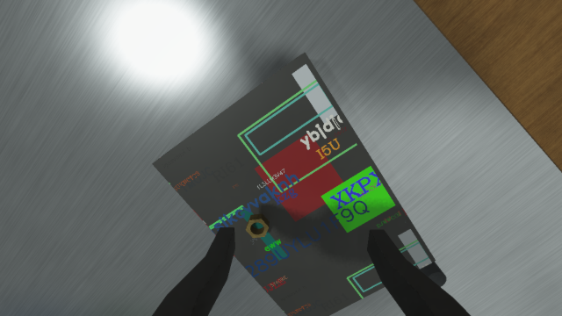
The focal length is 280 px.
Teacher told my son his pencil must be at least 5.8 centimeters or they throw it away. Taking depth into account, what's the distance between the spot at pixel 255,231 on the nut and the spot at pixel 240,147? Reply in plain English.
They're about 7 centimeters apart.
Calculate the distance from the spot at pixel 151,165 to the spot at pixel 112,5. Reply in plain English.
I'd say 13 centimeters.
